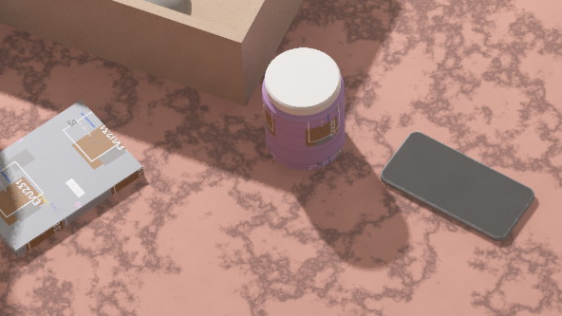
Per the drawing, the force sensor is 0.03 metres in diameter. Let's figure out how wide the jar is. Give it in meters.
Looks like 0.09 metres.
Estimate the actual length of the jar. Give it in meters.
Somewhere around 0.13 metres.
